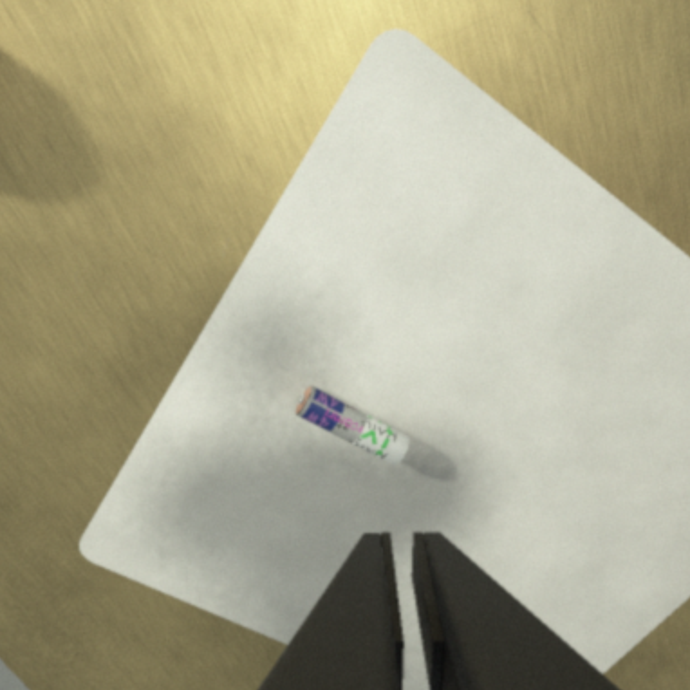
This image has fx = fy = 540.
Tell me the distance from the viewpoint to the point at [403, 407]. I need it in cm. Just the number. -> 23.9
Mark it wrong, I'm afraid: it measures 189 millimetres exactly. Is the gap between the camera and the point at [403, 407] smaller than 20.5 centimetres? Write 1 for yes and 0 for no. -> 1
